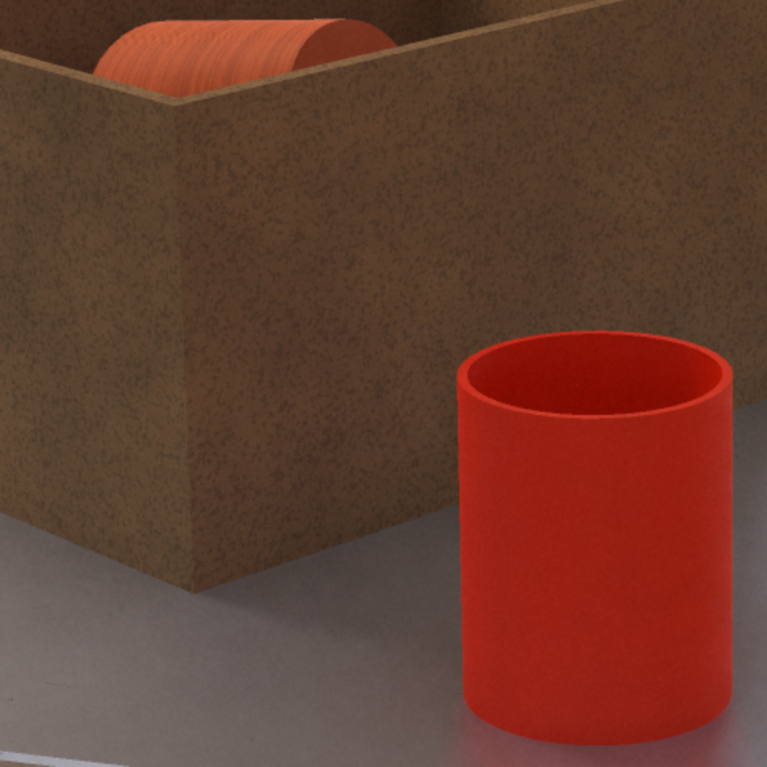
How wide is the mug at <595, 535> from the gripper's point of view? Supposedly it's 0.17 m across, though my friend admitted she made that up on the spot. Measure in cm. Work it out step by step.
Depth ~ 116.5 cm
Edge pixels: (460, 537), (730, 537)
Size in the image = 730 - 460 = 270 px
Focal length ~ 3820 px
Real size = depth * size in the image / focal length = 116.5 * 270 / 3820 = 8.2 cm
